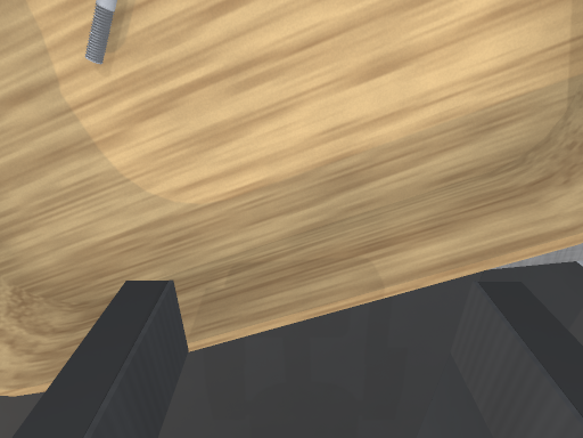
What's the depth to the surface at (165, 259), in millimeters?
It's roughly 172 millimeters from the lens.
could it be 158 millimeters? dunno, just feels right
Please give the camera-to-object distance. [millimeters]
Depth: 172 millimeters.
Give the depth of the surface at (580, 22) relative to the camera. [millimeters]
Around 120 millimeters.
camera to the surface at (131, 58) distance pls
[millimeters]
The surface at (131, 58) sits about 125 millimeters away.
